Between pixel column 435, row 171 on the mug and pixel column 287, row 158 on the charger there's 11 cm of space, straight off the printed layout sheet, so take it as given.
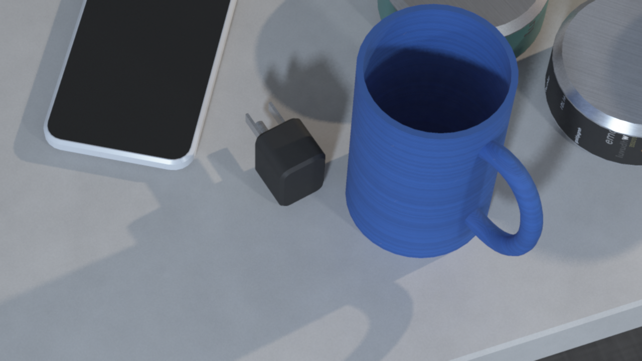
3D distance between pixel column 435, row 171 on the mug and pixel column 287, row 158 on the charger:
11 cm
